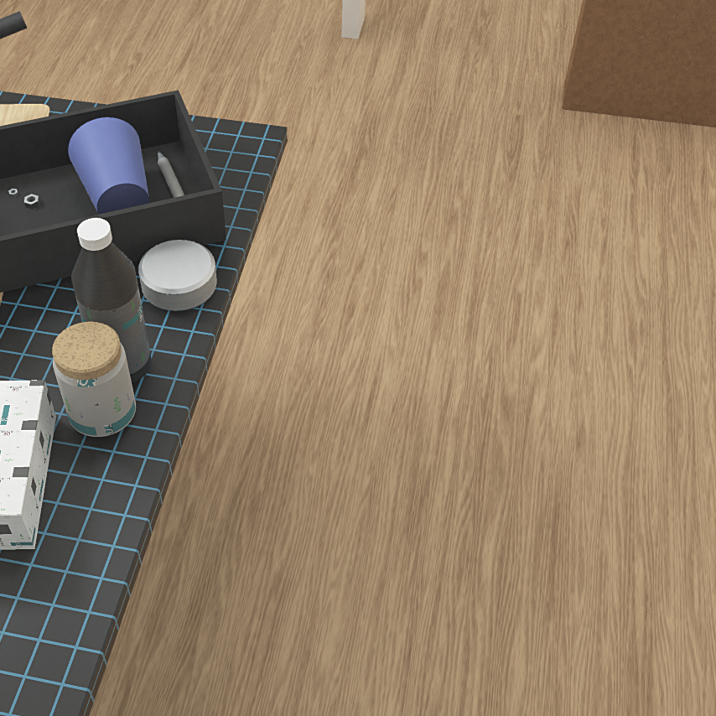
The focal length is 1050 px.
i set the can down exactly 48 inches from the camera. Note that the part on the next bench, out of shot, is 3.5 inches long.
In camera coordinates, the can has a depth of 48 inches.
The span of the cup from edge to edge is 3.2 inches.
